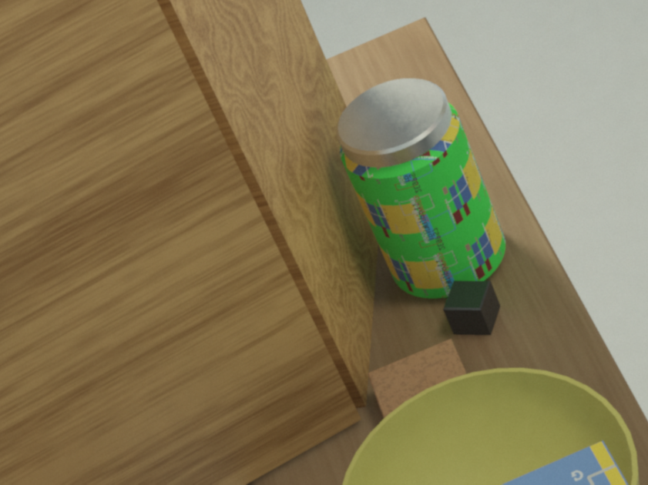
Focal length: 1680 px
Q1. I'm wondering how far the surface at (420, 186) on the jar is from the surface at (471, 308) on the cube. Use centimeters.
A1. approx. 9 centimeters

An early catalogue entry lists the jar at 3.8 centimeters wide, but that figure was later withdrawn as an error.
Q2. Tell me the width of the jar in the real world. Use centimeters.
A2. approx. 8.2 centimeters

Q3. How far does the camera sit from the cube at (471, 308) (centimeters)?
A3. approx. 112.8 centimeters

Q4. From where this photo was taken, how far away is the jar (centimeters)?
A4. approx. 111.6 centimeters

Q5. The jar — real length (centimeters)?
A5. approx. 14.7 centimeters

